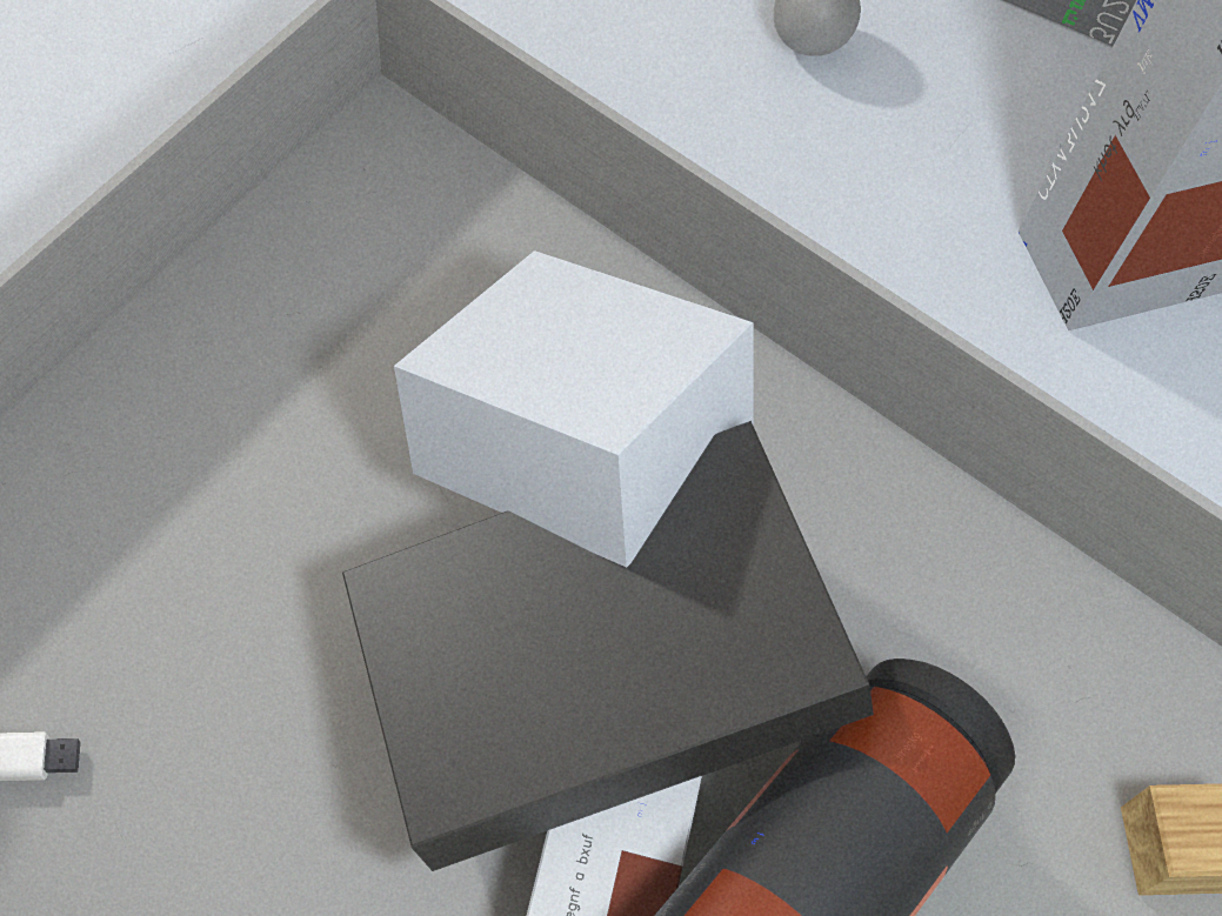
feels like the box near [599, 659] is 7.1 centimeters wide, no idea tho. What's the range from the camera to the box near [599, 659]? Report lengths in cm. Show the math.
Real size ≈ 9.7 cm
Edge pixels: (558, 535), (650, 793)
Size in pixels = √((650 - 558)² + (793 - 535)²) = 274 px
Focal length ≈ 1660 px
Depth = focal length × real size / size in pixels = 1660 × 9.7 / 274 = 58.8 cm
